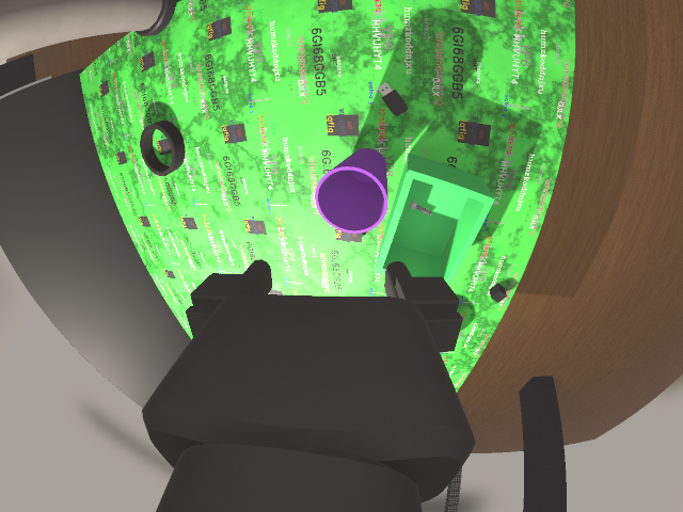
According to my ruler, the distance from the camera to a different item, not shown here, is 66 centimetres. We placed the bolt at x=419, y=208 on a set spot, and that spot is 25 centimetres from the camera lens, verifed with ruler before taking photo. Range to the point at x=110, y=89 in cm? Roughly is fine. 23
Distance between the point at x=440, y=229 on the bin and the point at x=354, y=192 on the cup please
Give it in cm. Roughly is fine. 10
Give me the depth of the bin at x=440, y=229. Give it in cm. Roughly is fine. 26
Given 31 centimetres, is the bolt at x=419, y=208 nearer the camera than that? Yes
